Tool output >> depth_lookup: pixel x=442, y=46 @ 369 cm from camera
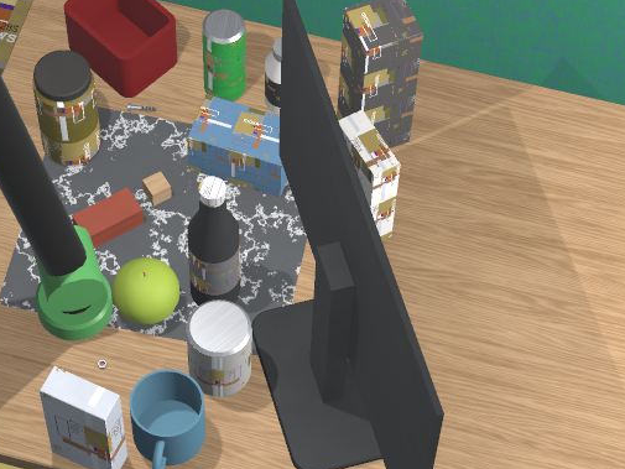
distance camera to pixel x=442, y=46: 369 cm
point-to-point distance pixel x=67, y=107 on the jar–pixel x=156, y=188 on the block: 21 cm
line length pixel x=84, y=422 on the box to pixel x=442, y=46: 121 cm
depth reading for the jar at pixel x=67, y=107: 309 cm
